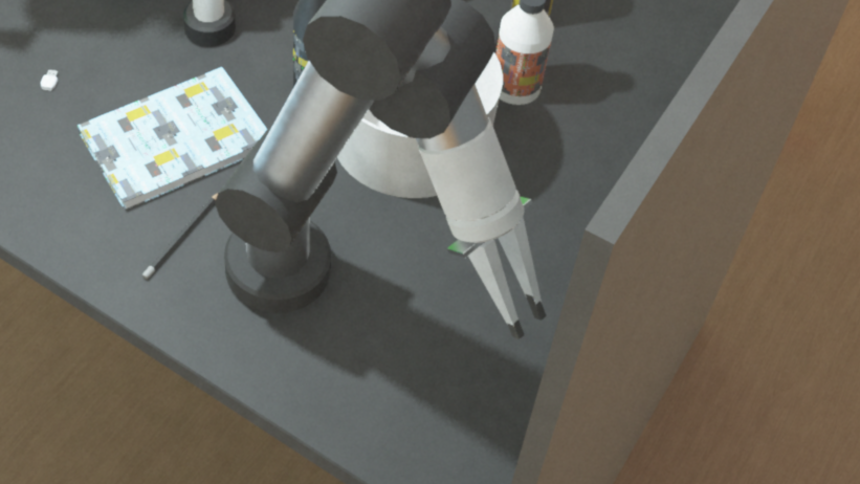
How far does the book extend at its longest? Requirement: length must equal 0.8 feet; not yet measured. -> 0.7 feet.
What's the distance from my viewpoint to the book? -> 5.1 feet.
